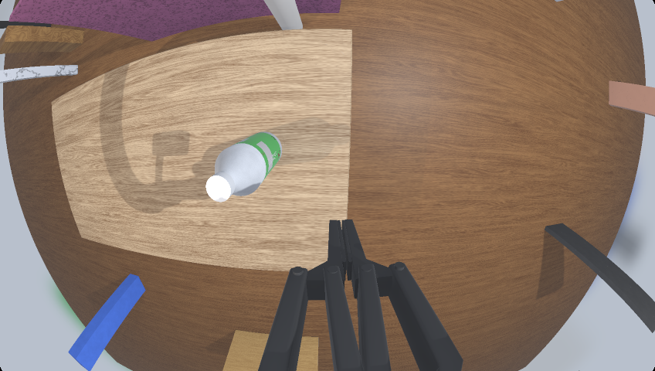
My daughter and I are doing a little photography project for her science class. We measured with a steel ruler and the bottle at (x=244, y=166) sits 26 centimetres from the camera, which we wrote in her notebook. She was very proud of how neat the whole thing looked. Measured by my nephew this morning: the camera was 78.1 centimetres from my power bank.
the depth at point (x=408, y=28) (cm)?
85
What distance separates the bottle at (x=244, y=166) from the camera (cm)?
26
